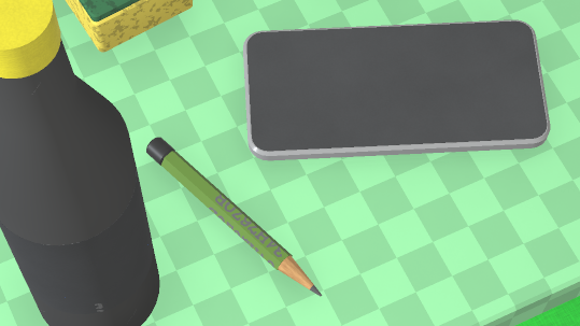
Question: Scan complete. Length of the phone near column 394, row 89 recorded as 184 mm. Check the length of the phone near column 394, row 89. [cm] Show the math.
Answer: Actual size = 18.4 cm (your figure)
No estimate is needed, so the answer is 18.4 cm.
